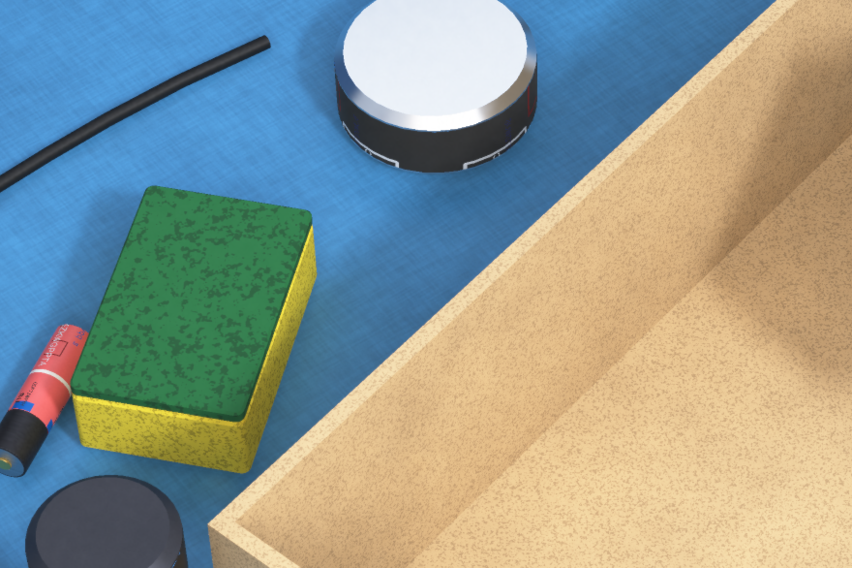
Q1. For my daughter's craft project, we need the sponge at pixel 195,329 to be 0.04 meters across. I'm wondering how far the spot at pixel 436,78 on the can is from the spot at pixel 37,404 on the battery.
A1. 0.22 meters

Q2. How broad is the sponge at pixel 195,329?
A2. 0.08 meters

